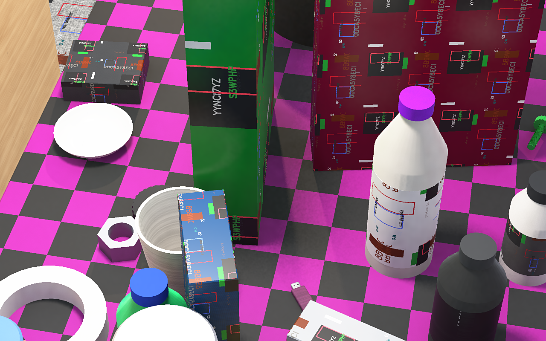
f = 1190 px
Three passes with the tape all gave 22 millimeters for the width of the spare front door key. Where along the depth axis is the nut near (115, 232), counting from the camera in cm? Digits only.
114.3
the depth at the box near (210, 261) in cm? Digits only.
90.3
